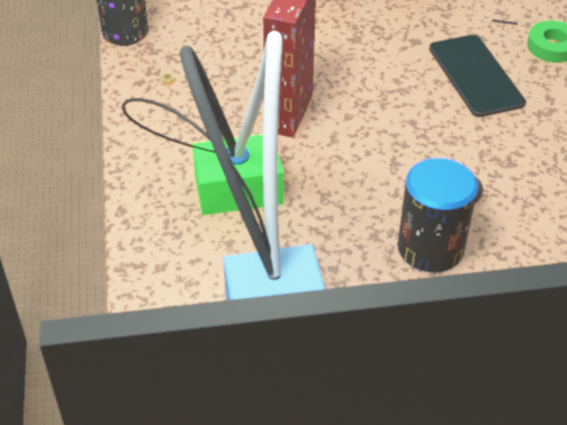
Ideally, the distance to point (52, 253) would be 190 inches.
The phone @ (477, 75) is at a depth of 50.5 inches.
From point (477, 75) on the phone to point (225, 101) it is 13.1 inches.
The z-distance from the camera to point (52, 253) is 89.5 inches.
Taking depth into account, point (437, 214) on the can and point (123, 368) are 17.2 inches apart.
